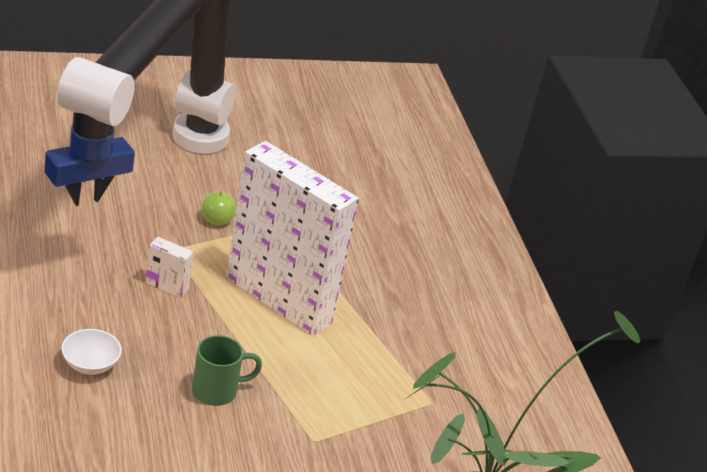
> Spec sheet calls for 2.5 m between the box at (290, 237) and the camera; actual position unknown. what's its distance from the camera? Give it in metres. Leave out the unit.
2.49
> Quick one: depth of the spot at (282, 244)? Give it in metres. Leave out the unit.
2.51
